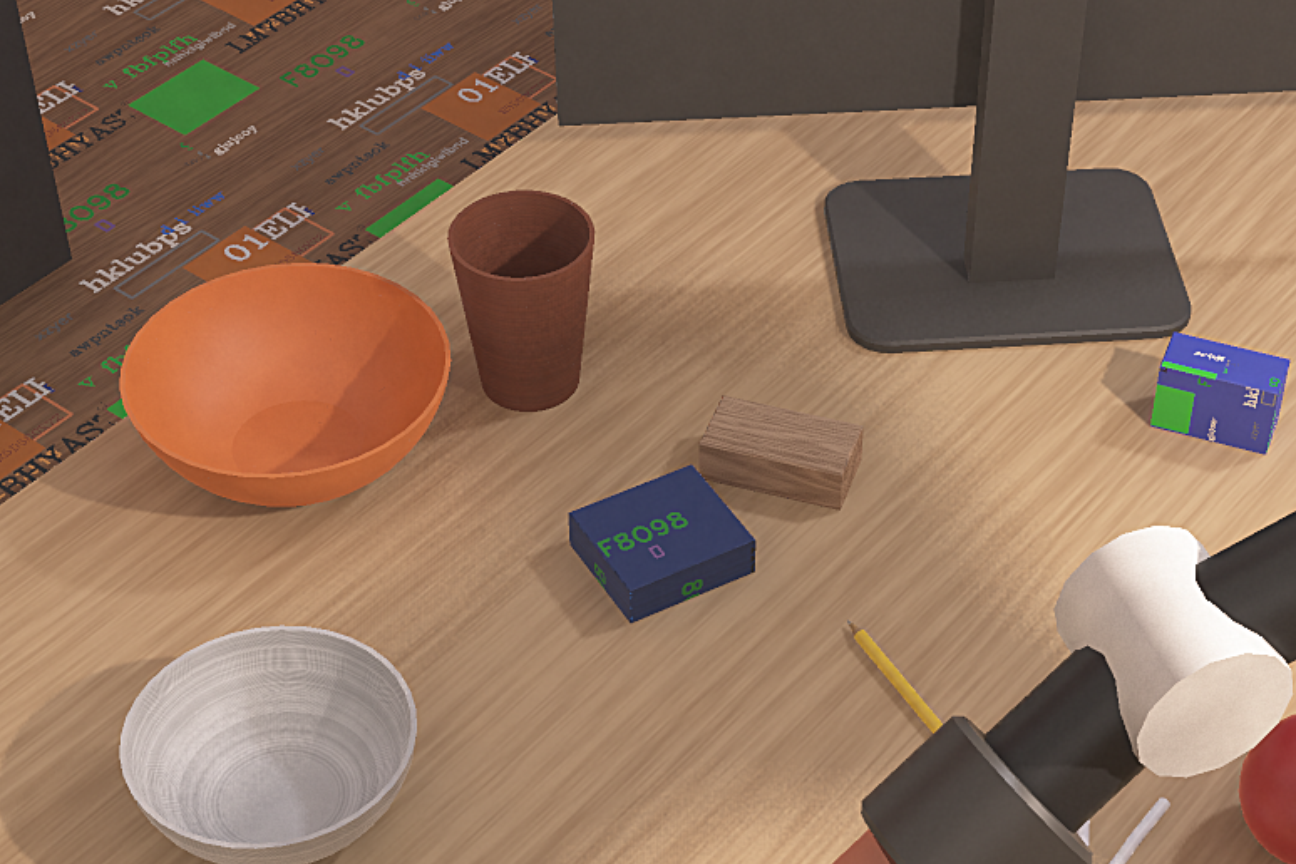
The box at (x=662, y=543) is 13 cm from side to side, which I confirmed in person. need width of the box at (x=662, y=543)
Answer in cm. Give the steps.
True size ~ 13.0 cm (your figure)
So the width is 13.0 cm.
